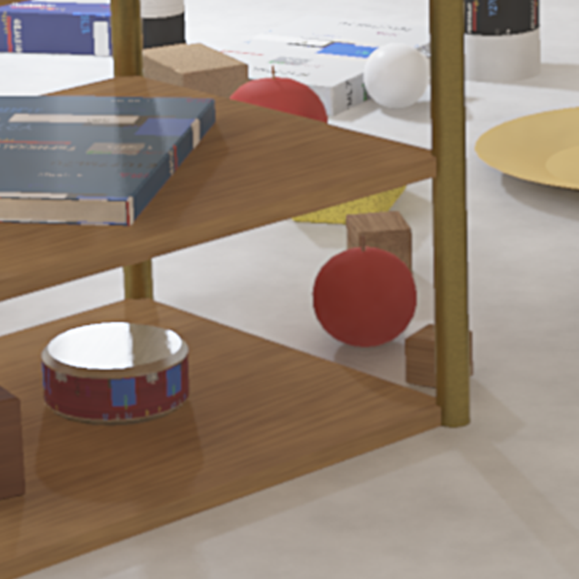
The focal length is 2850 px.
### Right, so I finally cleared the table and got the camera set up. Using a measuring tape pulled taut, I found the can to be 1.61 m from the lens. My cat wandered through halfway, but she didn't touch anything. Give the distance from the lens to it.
1.61 m

